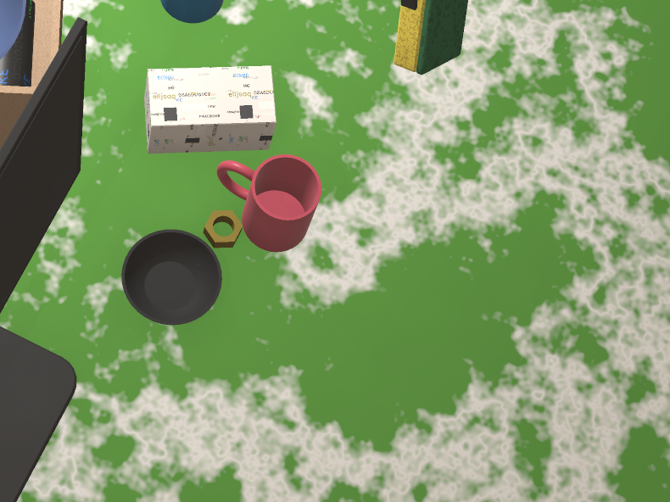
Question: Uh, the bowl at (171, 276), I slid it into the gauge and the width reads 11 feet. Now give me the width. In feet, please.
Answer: It looks closer to 0.3 feet, so I'd double-check that 11 feet.

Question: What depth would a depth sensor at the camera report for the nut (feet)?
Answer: About 5.7 feet

